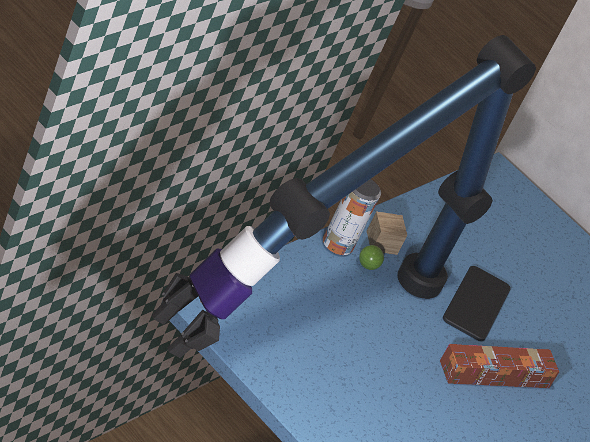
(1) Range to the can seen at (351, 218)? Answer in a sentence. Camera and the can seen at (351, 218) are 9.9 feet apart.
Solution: The answer is 9.9 feet.
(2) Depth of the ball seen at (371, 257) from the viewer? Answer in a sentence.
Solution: That's 10 feet.
